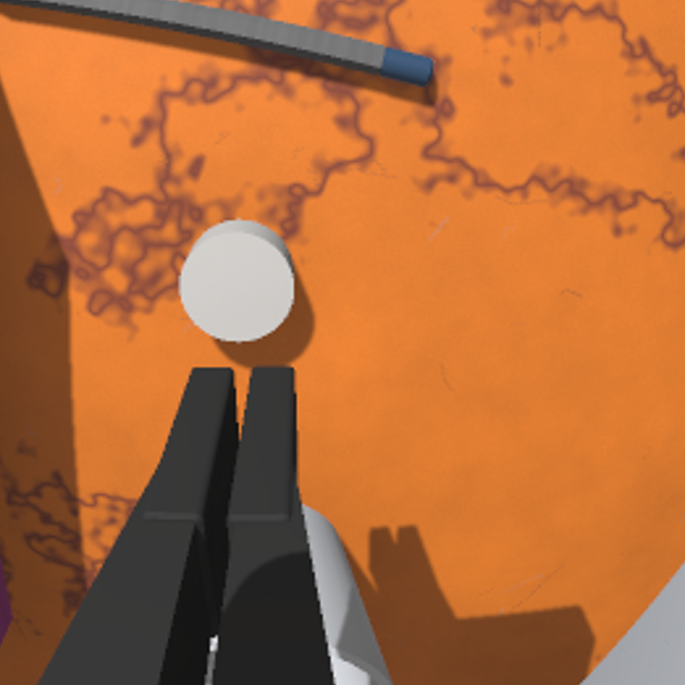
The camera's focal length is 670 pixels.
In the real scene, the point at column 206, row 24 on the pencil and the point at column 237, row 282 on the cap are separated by 7.1 cm, point to point.
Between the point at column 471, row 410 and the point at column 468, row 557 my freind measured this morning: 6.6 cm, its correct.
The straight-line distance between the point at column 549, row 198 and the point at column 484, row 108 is 3.5 cm.
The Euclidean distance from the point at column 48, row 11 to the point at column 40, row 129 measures 3.5 cm.
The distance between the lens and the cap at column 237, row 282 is 18.1 cm.
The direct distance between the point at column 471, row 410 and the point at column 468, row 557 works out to 6.6 cm.
